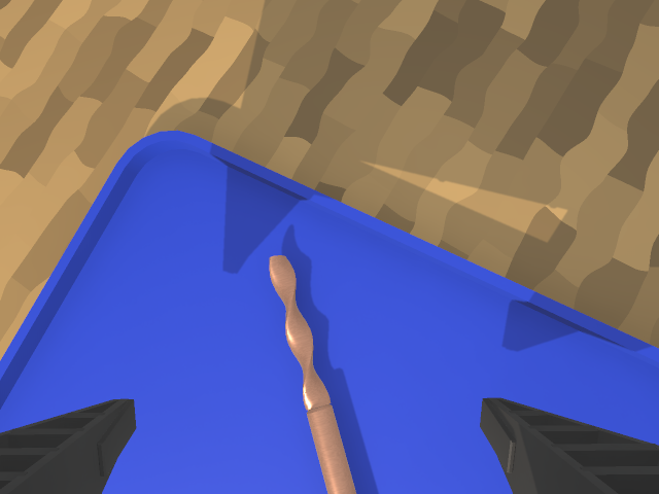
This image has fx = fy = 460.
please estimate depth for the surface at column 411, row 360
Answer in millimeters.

Approx. 142mm.

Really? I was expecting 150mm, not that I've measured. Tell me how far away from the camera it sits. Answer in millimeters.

Approx. 142mm.

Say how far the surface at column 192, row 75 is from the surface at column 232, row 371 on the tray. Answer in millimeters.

Approx. 111mm.

